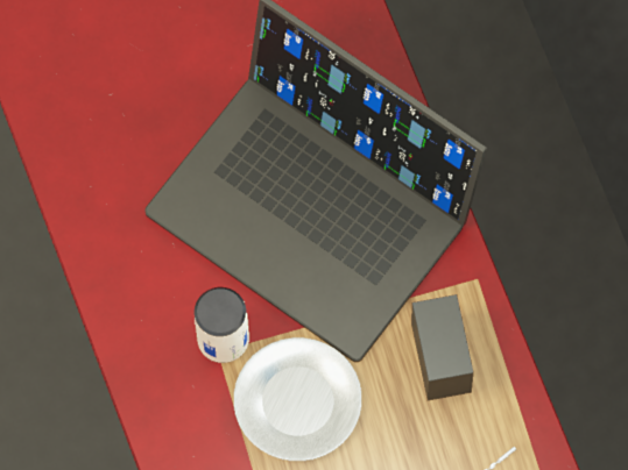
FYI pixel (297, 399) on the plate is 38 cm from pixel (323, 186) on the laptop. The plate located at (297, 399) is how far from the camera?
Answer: 620 cm
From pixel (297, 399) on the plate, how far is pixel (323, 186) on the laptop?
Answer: 38 cm
